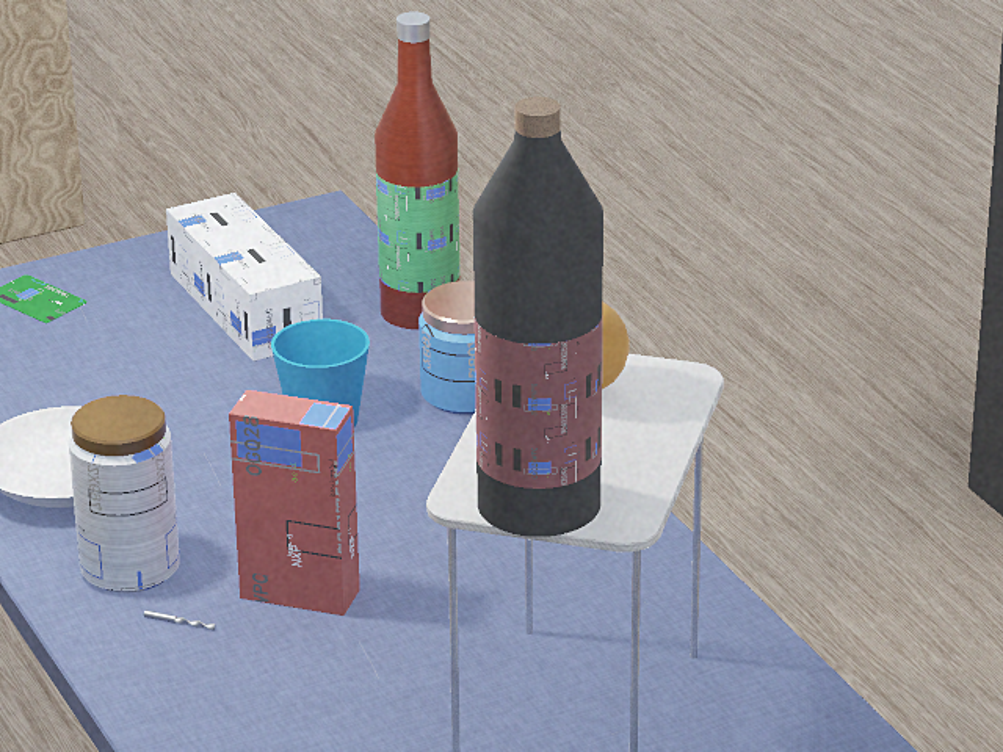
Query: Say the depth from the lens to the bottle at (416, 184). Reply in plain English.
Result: 9.6 ft.
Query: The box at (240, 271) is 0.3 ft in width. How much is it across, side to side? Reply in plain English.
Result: From what you told me, 0.3 ft.
